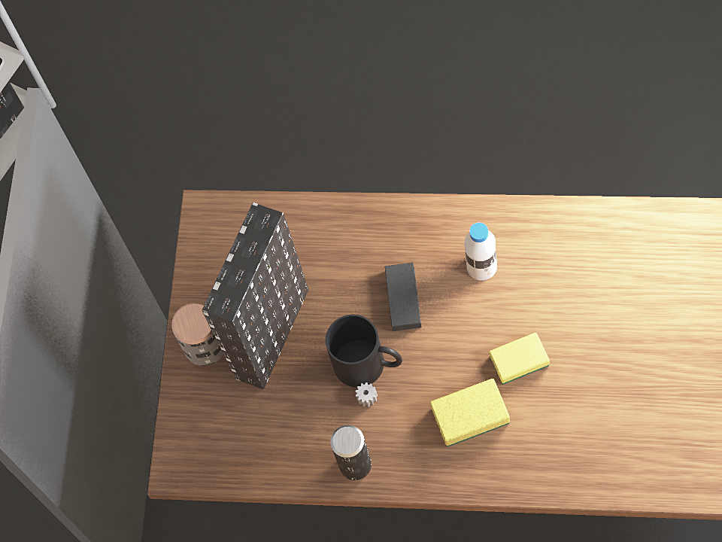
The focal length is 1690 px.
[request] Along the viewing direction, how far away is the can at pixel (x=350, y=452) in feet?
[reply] The depth is 8.6 feet.
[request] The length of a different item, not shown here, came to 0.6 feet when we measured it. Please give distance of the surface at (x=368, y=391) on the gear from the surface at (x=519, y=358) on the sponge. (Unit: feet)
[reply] 0.8 feet
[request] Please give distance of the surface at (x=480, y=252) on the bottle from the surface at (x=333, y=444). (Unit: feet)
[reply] ~1.3 feet
